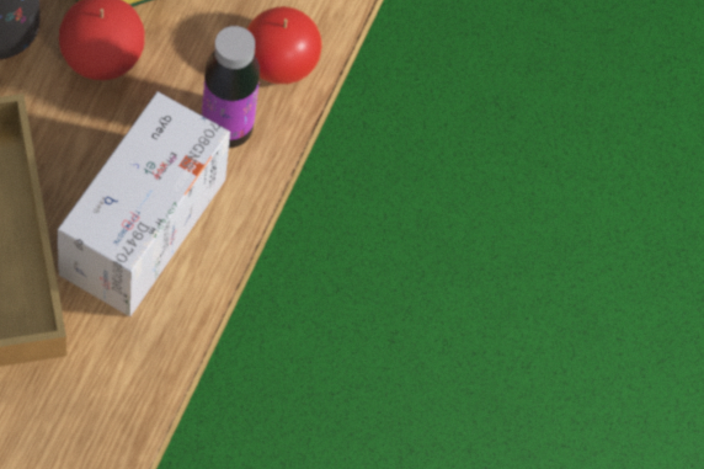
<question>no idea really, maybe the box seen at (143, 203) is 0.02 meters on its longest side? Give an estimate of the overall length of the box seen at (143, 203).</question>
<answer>~0.16 meters</answer>
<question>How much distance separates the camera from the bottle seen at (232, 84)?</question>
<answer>~1.89 meters</answer>
